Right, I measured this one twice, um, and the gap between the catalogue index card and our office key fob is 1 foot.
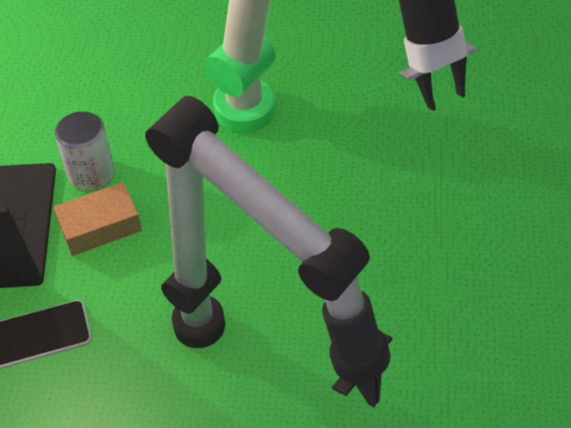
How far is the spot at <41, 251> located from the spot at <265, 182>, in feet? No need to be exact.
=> 2
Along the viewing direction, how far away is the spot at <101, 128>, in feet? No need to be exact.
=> 6
